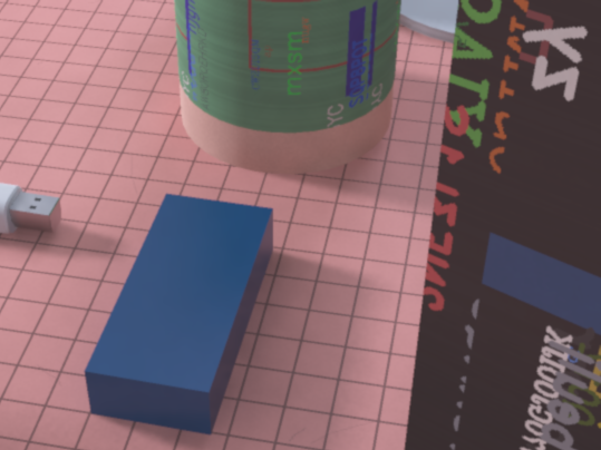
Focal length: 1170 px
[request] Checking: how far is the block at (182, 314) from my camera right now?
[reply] 28.3 cm.
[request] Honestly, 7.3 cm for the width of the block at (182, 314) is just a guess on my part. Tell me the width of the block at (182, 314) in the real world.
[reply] 3.2 cm.
